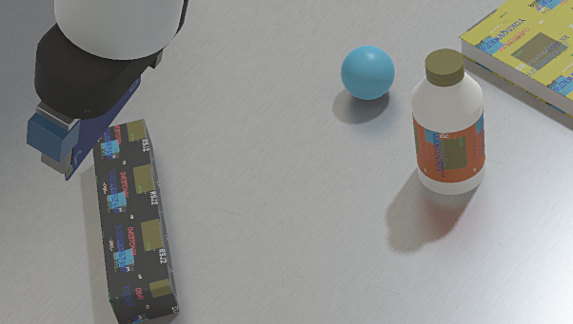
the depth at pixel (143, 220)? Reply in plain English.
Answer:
The distance between the lens and pixel (143, 220) is 38.2 inches.
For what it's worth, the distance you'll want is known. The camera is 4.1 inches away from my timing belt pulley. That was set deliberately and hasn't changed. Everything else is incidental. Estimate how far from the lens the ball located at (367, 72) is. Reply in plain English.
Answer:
The ball located at (367, 72) sits 41.3 inches from the camera.
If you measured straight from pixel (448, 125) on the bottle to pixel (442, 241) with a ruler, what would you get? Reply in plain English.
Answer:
A string stretched from pixel (448, 125) on the bottle to pixel (442, 241) would measure 3.8 inches.
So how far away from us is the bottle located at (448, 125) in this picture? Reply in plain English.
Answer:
The scene depth at the bottle located at (448, 125) is 36.7 inches.
